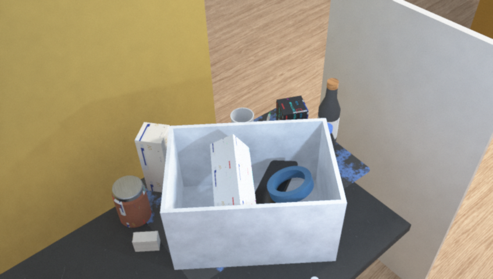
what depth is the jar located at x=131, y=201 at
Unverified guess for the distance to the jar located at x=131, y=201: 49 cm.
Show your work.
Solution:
True size ≈ 7.8 cm
Edges: (116, 206), (147, 196)
Apparent size = √((147 − 116)² + (206 − 196)²) = 33 px
Focal length ≈ 480 px
Distance from the camera = focal length × true size / apparent size = 480 × 7.8 / 33 = 113.5 cm
